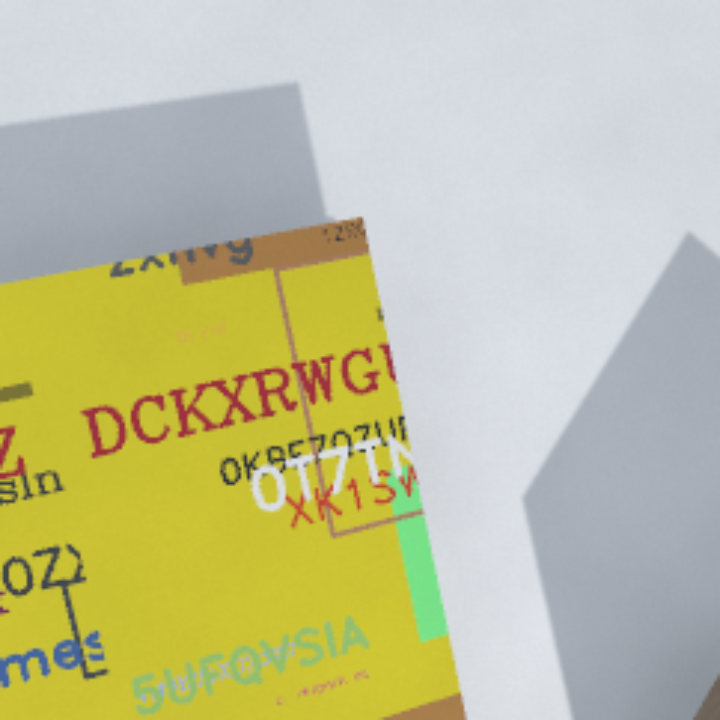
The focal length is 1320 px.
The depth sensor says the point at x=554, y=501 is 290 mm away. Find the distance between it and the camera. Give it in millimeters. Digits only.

290

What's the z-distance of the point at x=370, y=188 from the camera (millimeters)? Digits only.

278

